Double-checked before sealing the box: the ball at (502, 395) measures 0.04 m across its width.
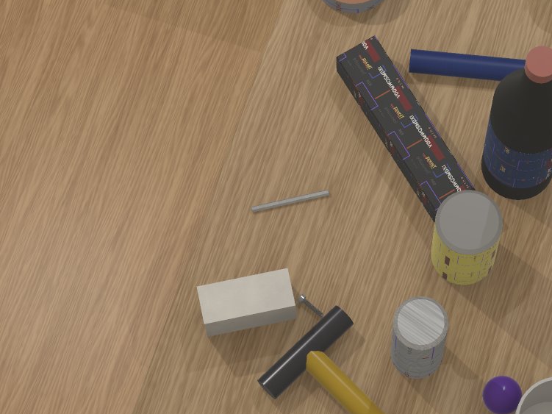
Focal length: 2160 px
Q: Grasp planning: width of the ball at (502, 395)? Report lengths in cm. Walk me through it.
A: Actual size = 4.0 cm (given)
Answer: 4.0 cm
